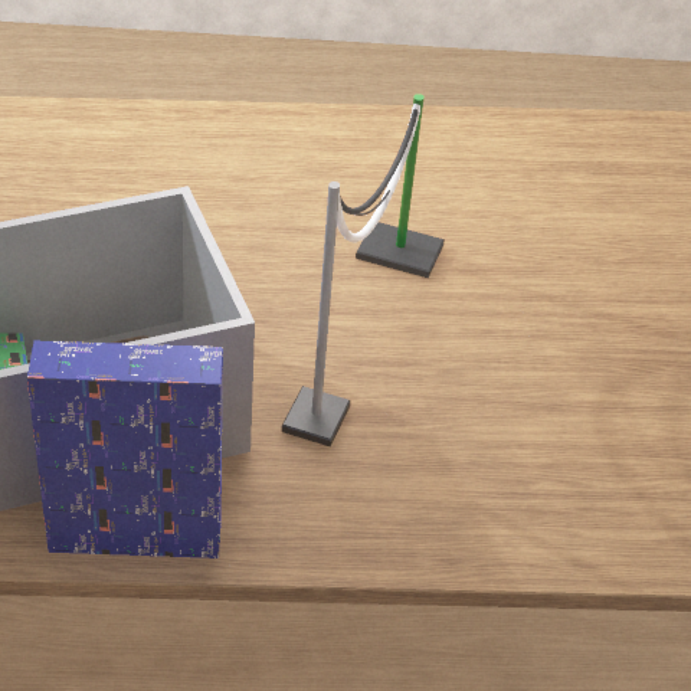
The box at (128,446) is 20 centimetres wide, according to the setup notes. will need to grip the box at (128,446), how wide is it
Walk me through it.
Real span = 20.0 cm, as given
No estimate is needed, so the answer is 20.0 cm.
